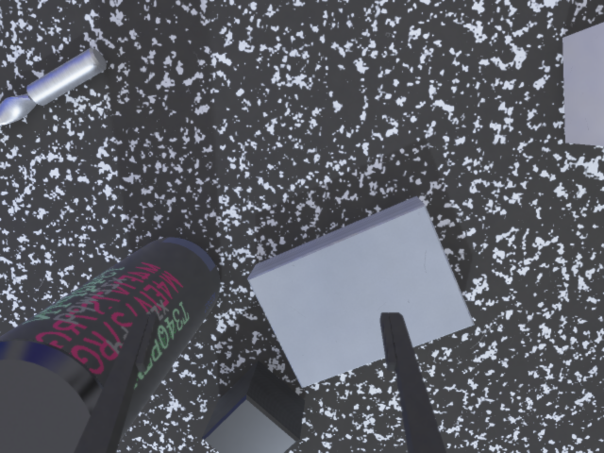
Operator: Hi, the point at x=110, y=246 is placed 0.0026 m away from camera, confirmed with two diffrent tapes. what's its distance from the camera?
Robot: I think there's been a mix-up: it looks like 0.268 m, not 0.0026 m.
